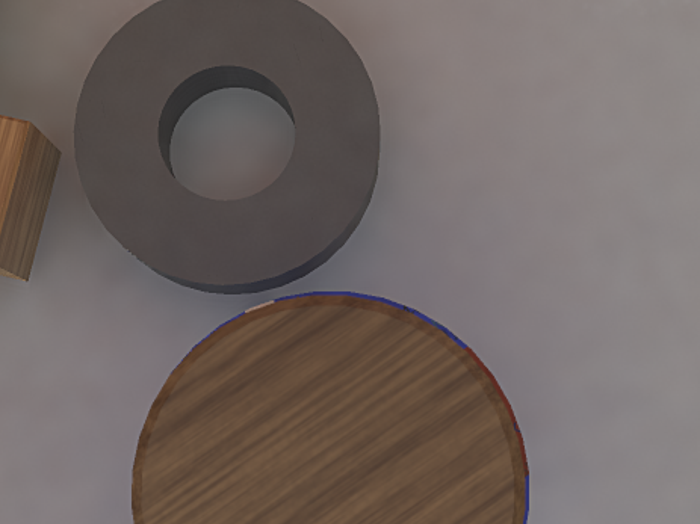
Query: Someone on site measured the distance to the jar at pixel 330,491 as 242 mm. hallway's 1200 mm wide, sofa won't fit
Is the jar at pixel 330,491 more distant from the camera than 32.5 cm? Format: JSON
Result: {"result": false}
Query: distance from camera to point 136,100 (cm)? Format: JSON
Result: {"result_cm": 34.8}
